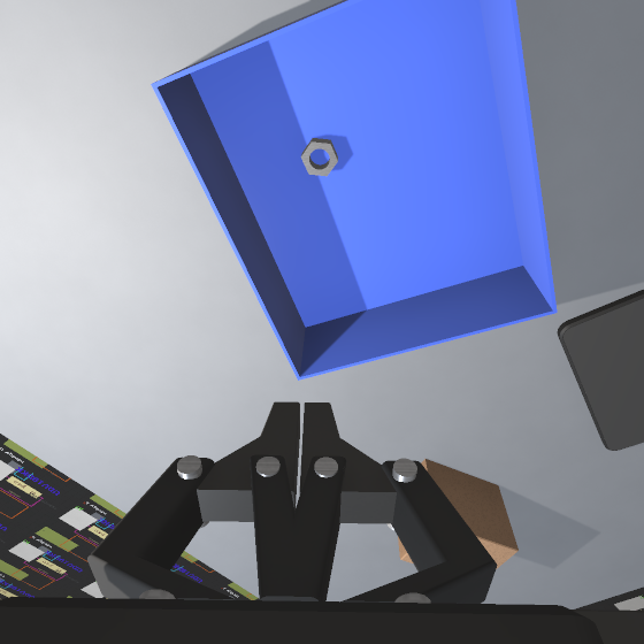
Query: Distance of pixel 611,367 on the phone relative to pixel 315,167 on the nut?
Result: 268 mm.
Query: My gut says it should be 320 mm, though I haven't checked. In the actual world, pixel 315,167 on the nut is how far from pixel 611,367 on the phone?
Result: 268 mm.
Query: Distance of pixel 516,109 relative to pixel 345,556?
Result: 466 mm.
